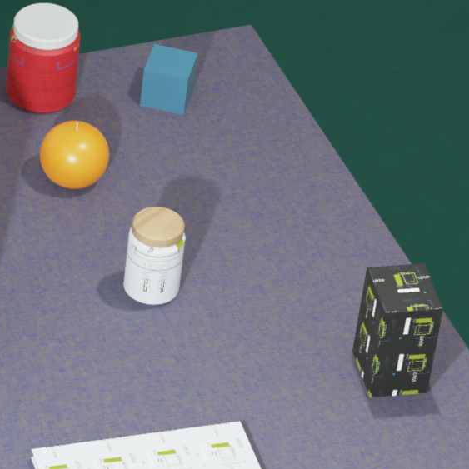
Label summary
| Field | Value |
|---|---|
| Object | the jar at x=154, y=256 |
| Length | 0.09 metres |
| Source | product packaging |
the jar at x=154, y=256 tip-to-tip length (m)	0.09
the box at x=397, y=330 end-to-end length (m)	0.12
